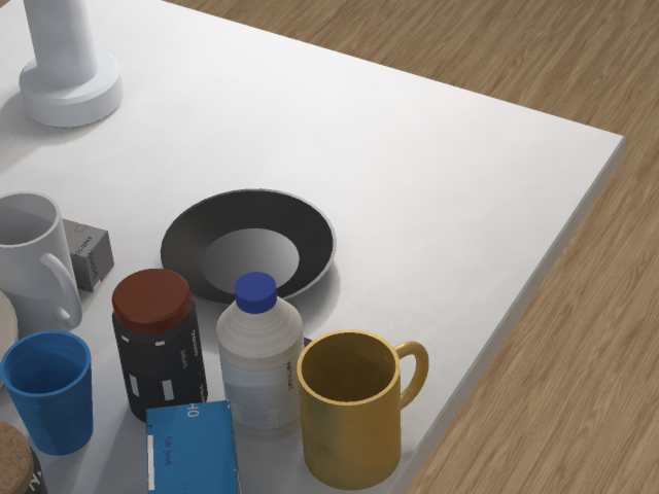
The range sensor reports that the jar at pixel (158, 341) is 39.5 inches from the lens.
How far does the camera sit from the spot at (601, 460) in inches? About 71.1 inches.
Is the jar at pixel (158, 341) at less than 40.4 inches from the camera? Yes.
